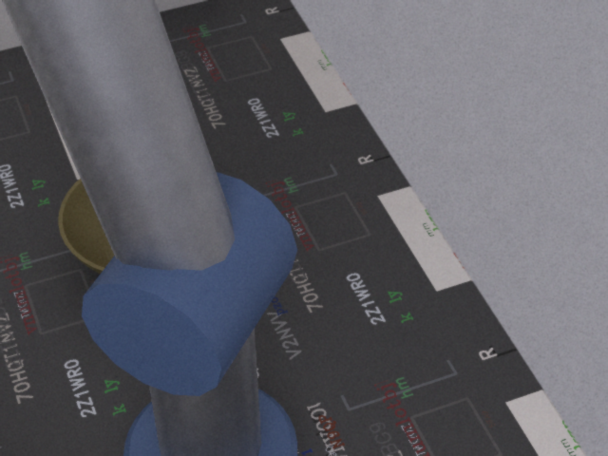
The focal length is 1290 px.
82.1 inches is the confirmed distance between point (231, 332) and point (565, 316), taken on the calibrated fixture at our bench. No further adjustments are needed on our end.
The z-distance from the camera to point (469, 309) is 48.5 inches.
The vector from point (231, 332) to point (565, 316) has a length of 82.1 inches.
